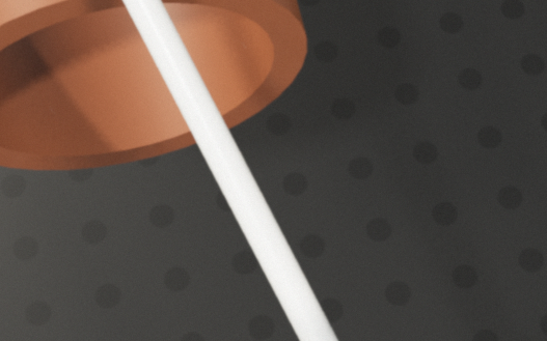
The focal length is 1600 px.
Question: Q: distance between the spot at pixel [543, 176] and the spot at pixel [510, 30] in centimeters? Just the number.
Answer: 7.7

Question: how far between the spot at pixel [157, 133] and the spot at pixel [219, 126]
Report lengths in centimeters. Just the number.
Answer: 10.9

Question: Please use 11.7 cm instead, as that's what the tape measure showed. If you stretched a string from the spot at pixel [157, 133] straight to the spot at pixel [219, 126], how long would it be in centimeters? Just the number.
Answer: 11.7

